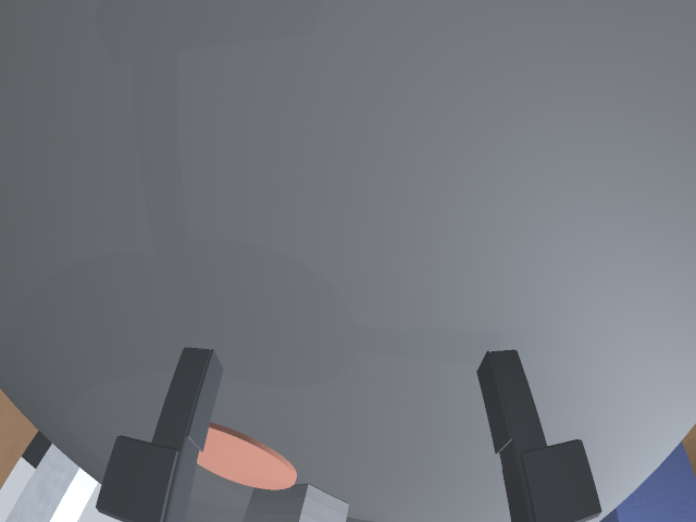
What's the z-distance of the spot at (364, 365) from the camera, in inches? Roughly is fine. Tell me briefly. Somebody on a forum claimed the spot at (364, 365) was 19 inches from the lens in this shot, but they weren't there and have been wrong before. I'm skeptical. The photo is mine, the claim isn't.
Somewhere near 5 inches.

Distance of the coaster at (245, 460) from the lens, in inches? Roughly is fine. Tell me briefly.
About 8 inches from the camera.

